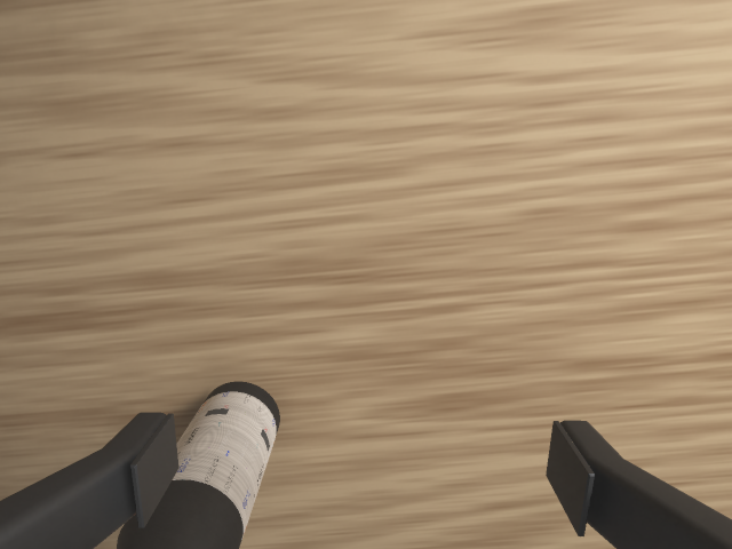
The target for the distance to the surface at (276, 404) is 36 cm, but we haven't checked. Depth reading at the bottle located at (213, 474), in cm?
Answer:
Around 25.2 cm.
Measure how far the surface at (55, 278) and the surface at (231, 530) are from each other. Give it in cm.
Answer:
Around 20.9 cm.
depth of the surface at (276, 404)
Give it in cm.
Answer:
Around 34.8 cm.
